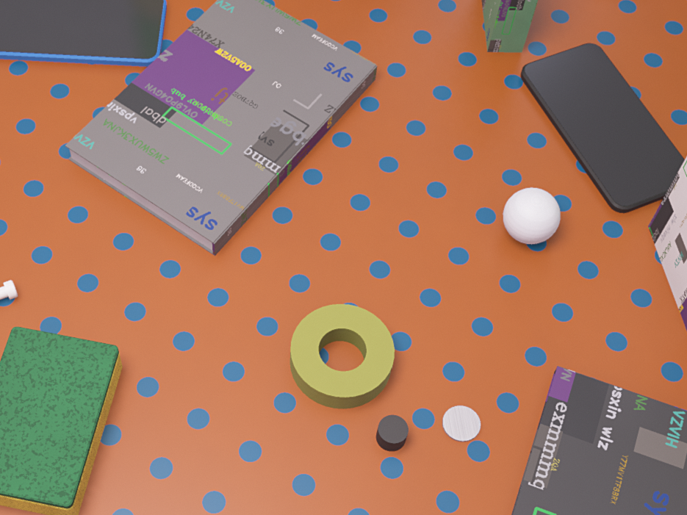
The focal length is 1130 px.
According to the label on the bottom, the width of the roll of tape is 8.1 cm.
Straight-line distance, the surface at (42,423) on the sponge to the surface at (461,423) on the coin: 32.3 cm.
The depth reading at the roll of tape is 88.5 cm.
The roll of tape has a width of 8.1 cm.
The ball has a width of 4.6 cm.
